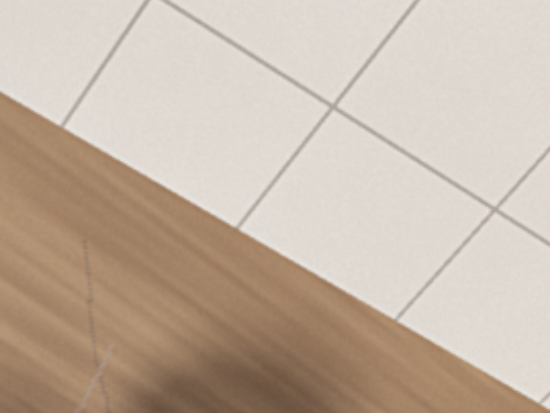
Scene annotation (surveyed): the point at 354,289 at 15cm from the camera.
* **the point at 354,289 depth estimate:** 15cm
